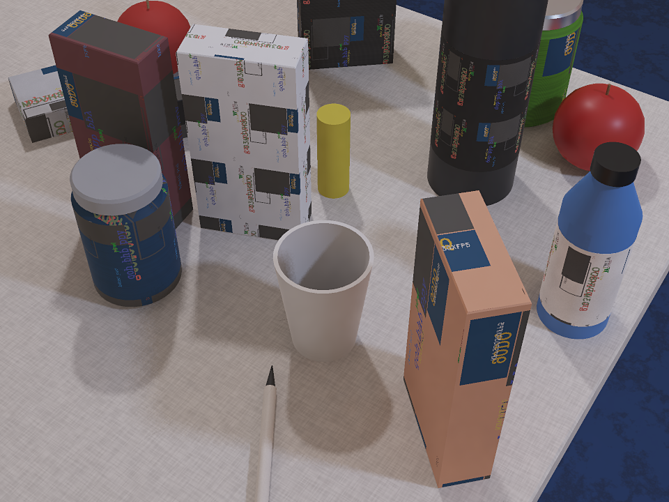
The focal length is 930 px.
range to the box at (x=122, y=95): 67.7 centimetres.
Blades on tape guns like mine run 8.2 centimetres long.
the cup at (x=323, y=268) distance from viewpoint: 68.5 centimetres.
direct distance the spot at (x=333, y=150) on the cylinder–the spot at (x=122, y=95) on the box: 17.9 centimetres.
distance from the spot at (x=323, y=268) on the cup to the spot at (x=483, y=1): 22.3 centimetres.
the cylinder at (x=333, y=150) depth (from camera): 76.5 centimetres.
